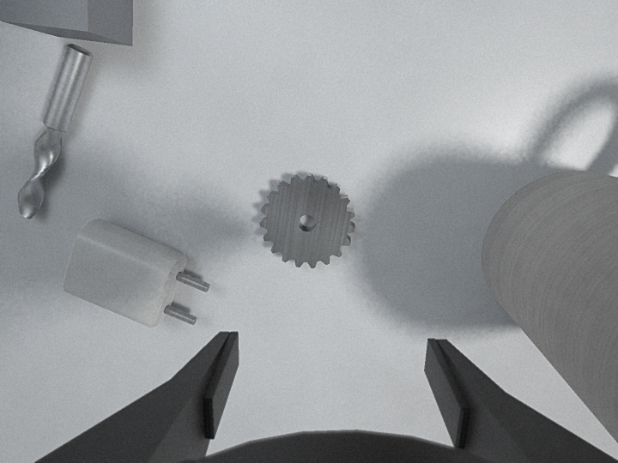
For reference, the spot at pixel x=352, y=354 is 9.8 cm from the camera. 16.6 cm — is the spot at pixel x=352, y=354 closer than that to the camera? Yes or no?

yes

